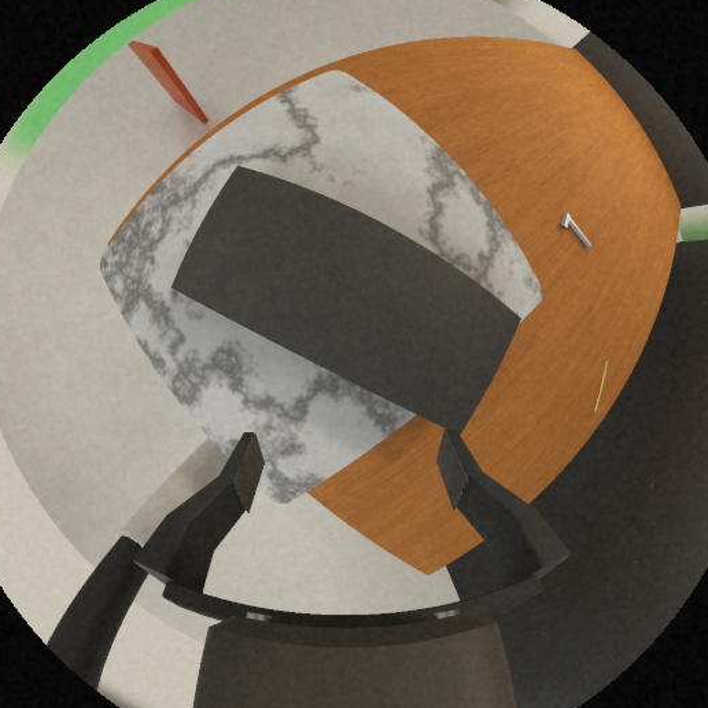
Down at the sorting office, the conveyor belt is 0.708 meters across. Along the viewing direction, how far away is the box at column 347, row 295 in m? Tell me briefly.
It's about 0.165 meters away.

